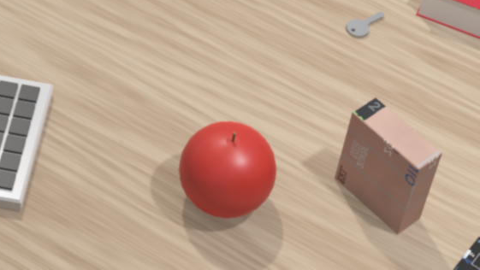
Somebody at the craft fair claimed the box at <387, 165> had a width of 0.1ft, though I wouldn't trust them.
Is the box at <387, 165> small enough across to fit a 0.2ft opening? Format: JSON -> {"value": false}
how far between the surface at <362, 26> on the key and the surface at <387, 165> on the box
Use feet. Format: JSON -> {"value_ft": 0.7}
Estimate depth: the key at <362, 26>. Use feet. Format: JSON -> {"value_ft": 5}
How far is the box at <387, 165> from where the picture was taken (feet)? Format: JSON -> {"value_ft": 4.4}
